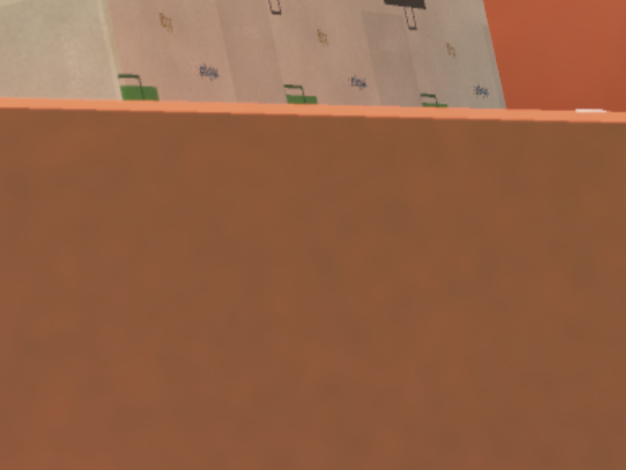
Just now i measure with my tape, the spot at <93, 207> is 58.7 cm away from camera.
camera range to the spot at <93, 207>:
58.7 cm
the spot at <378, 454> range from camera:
57.5 cm
